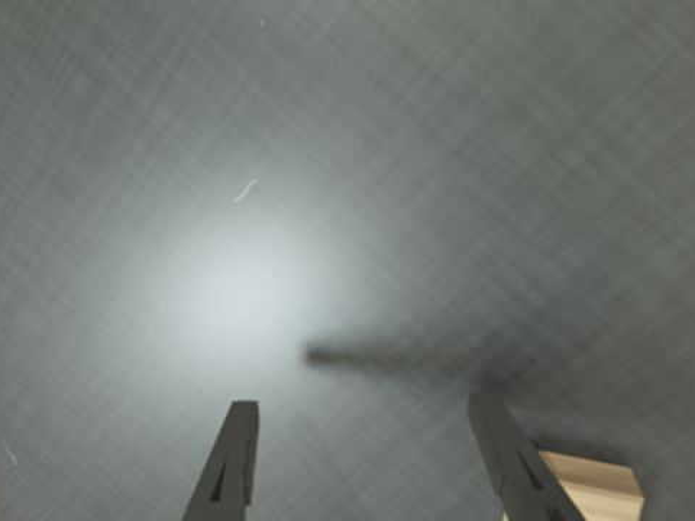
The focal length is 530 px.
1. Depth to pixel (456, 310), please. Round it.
12 centimeters
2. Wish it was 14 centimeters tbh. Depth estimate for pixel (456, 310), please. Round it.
12 centimeters
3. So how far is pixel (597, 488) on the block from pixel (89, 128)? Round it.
14 centimeters
